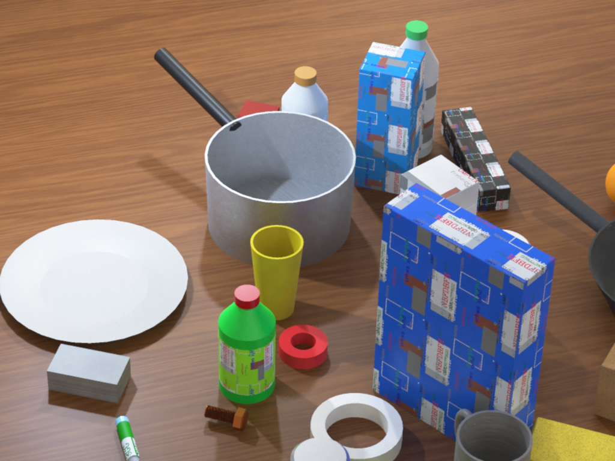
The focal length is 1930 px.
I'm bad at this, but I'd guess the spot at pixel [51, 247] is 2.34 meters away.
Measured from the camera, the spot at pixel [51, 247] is 2.57 meters away.
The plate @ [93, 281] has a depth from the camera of 2.53 meters.
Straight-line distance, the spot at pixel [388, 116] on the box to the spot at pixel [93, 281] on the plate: 0.46 meters.
